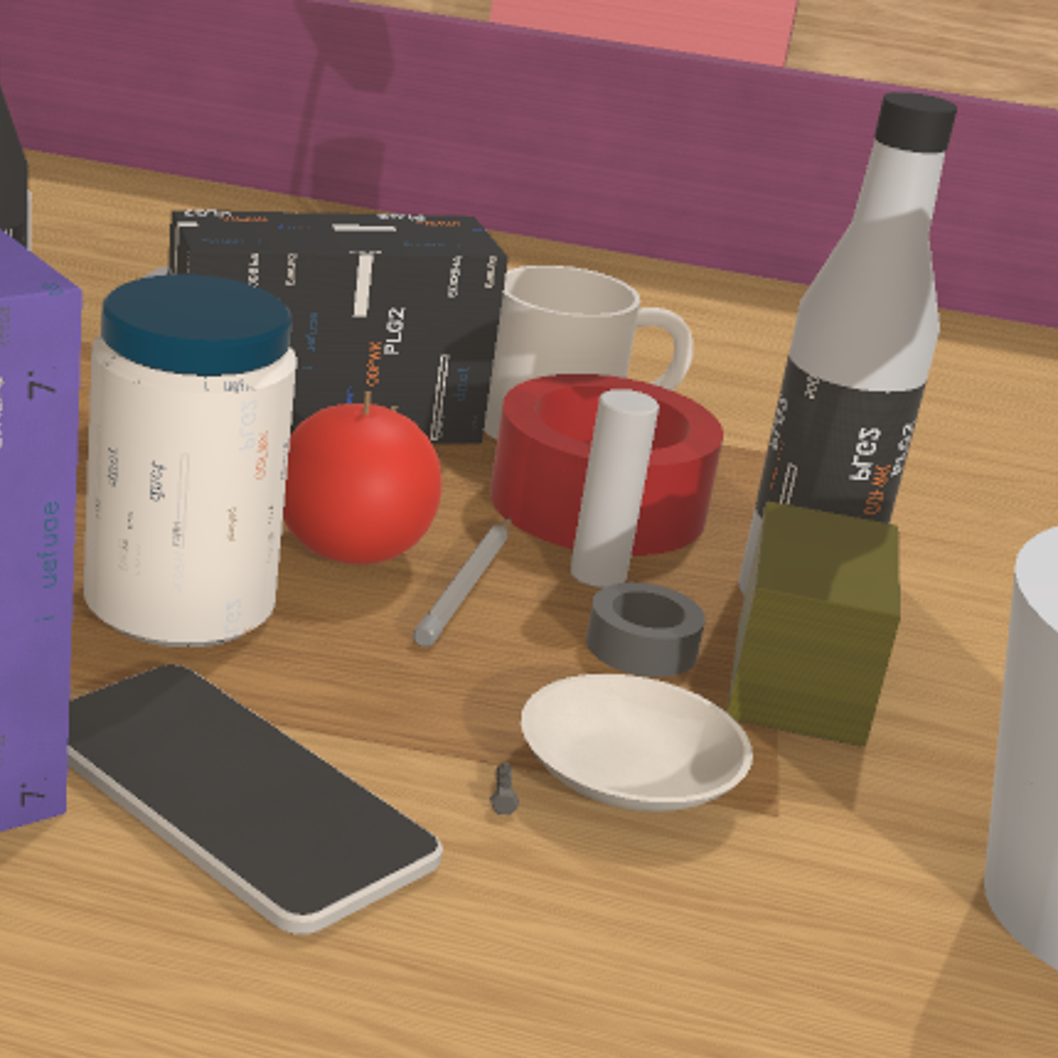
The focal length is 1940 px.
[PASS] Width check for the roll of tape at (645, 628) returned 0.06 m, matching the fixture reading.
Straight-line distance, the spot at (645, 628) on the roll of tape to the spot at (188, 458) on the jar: 0.27 m.
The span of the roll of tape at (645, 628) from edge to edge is 0.06 m.
